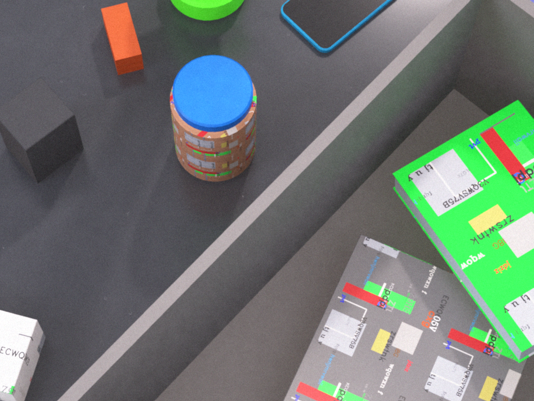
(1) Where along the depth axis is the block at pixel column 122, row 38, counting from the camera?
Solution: 1.45 m
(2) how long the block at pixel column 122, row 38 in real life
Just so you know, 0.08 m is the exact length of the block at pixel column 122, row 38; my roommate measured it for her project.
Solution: 0.08 m
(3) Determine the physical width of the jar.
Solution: 0.09 m
